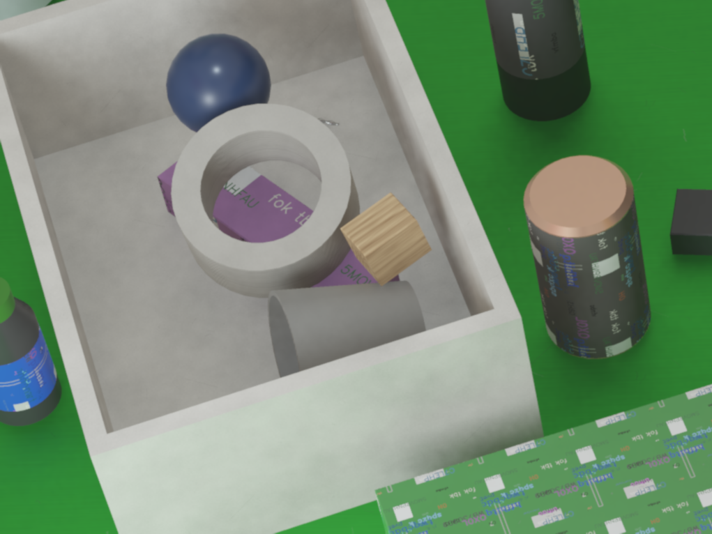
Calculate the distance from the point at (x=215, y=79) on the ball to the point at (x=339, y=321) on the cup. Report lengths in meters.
0.19 metres
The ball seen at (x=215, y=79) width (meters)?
0.06 metres
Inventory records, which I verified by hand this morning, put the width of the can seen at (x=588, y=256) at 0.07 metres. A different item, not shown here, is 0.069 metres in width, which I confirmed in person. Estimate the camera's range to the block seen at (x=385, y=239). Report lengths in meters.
2.03 metres
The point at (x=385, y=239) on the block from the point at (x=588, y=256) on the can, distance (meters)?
0.13 metres
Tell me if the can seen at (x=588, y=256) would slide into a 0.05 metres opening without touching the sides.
no
